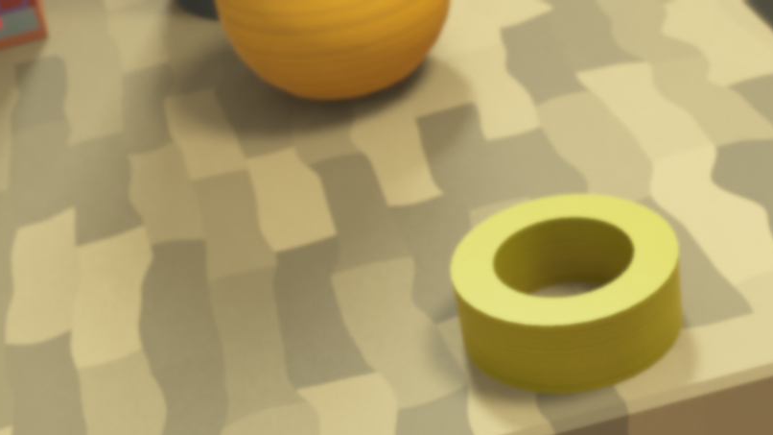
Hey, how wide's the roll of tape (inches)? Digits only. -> 2
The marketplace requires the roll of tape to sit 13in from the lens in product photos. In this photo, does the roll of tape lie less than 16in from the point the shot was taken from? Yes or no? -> yes
